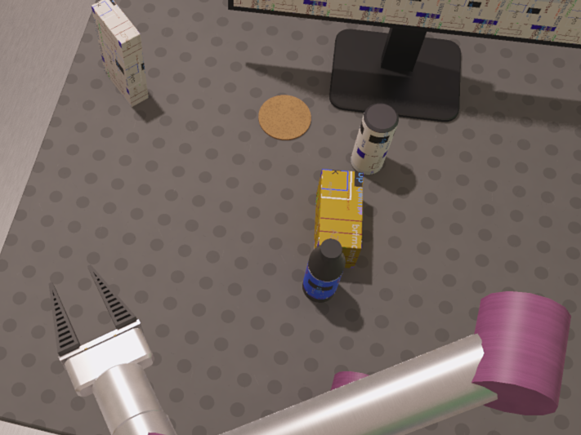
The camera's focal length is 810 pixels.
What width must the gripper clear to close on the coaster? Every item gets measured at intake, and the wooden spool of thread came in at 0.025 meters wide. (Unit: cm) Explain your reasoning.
Depth ≈ 137.3 cm
Edge pixels: (258, 117), (310, 117)
Size in pixels = 310 - 258 = 52 px
True size = depth * size in pixels / focal length = 137.3 * 52 / 810 = 8.8 cm
